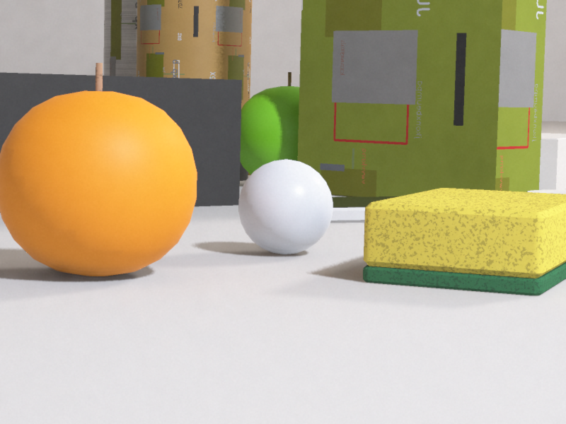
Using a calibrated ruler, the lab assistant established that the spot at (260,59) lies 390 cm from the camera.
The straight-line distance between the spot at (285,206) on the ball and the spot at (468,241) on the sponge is 9.9 cm.
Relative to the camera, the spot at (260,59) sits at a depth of 390 cm.
